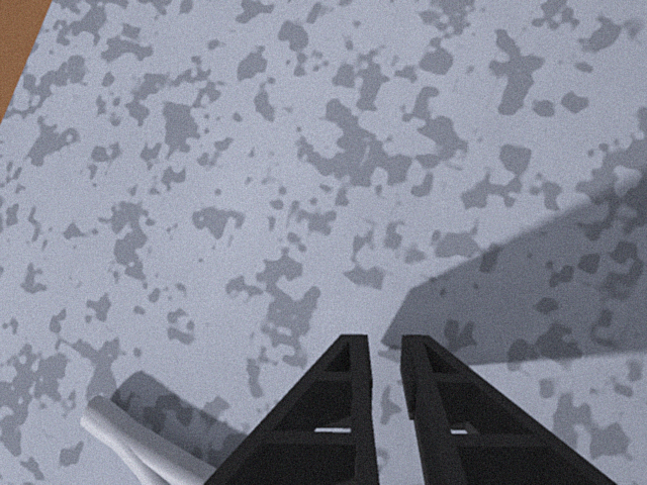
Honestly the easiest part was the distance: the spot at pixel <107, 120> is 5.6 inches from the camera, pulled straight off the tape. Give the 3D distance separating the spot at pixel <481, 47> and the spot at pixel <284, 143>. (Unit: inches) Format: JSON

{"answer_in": 1.7}

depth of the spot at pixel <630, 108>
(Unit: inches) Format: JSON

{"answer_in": 4.3}

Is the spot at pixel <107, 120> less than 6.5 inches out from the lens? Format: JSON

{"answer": true}

